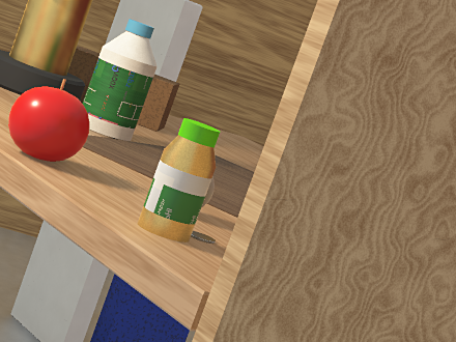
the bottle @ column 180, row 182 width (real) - 1.6 in
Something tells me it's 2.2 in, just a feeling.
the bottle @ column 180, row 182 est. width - 1.6 in
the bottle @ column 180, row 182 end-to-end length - 3.6 in
